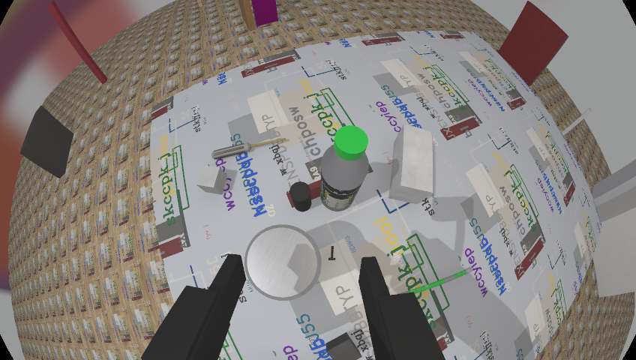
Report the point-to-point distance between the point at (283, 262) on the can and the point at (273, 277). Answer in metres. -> 0.016 m
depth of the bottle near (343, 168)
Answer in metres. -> 0.207 m
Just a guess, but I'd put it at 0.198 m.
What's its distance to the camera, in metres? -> 0.207 m
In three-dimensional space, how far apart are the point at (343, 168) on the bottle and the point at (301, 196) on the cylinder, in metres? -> 0.088 m
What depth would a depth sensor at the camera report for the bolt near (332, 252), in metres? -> 0.293 m
